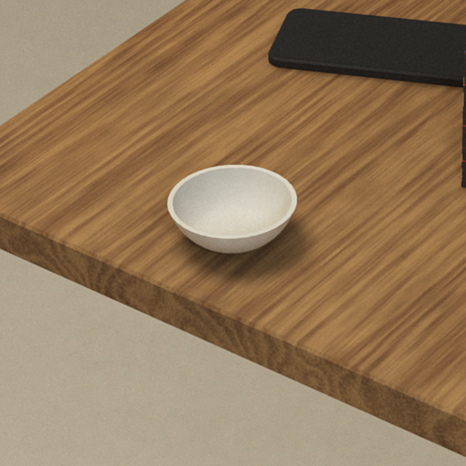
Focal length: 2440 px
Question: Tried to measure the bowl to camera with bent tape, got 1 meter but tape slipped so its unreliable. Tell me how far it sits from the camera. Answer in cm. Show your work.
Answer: Real span ≈ 7.6 cm
Edges: (168, 209), (294, 209)
Apparent span = 294 − 168 = 126 px
Depth = focal length × real span / apparent span = 2440 × 7.6 / 126 = 147.2 cm
